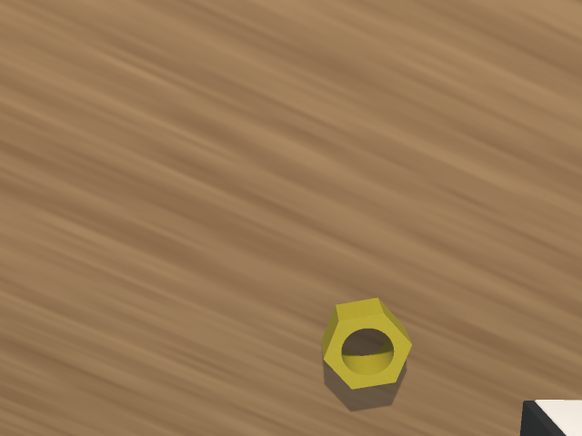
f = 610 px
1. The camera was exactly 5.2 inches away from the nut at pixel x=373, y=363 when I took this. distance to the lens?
5.2 inches
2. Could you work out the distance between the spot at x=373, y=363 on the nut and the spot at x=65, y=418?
2.9 inches
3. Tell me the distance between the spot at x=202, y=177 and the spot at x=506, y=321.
2.8 inches
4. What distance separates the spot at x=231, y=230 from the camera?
5 inches
